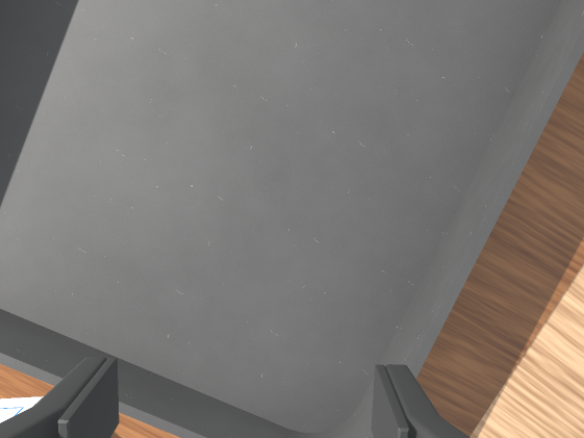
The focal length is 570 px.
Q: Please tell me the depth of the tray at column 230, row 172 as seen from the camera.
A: Around 278mm.
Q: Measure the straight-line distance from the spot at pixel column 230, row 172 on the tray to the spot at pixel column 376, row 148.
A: Around 71mm.
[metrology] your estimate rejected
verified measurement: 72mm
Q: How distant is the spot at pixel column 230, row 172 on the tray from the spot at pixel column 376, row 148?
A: 72mm.
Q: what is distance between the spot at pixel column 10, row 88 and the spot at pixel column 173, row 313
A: Around 133mm.
